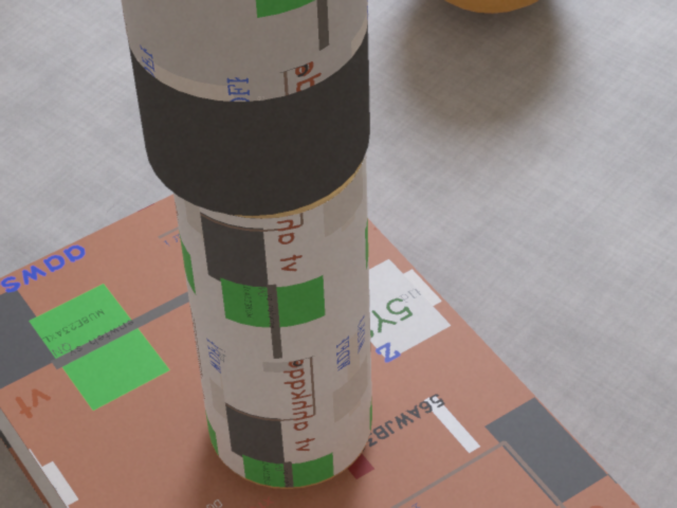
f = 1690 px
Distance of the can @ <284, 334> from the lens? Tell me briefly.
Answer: Close to 0.473 m.
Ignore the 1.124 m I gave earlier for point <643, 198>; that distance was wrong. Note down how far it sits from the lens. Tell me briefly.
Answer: Roughly 0.659 m.
